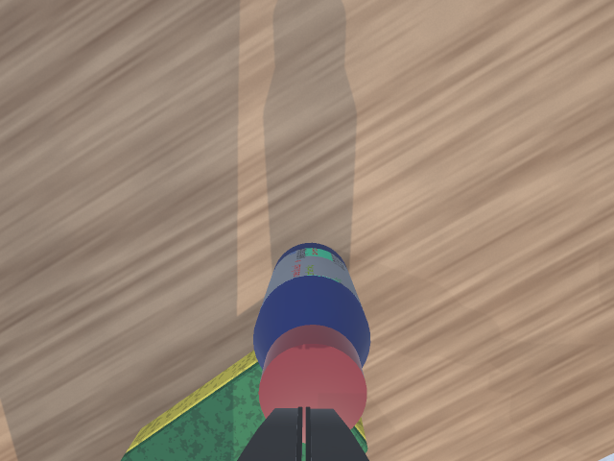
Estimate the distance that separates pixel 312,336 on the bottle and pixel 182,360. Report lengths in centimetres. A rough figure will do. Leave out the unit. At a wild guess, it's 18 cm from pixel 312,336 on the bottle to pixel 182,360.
15
